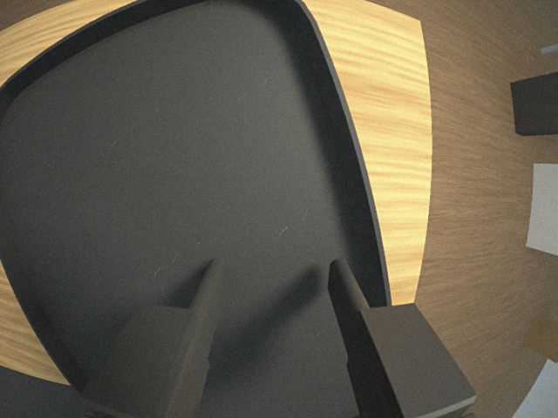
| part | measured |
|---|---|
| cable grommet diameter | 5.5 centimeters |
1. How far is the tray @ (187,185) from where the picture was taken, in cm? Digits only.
10.2
